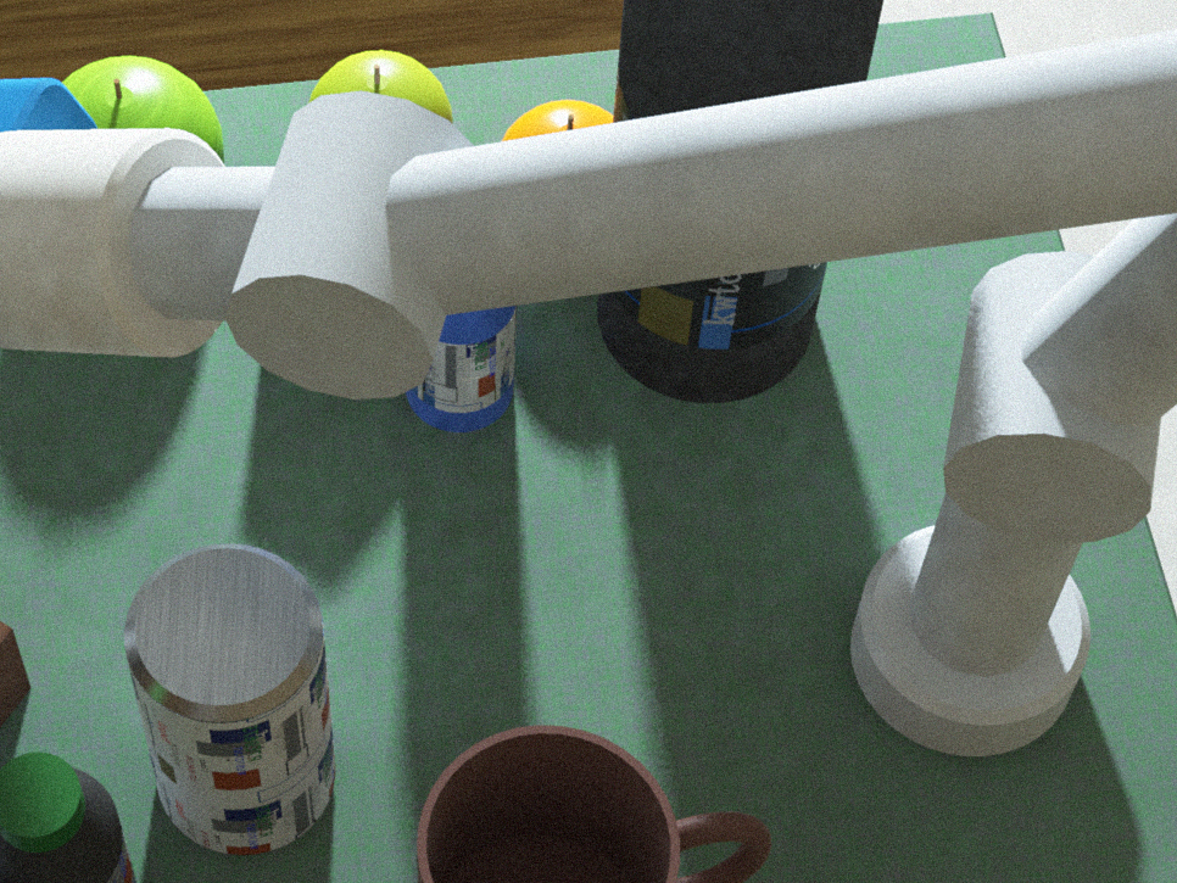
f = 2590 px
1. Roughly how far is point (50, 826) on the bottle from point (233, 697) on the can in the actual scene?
7.2 cm
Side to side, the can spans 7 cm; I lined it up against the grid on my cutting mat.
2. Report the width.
7 cm
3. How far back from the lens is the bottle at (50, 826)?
92 cm
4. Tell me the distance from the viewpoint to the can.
92 cm
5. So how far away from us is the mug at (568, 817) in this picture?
100.8 cm
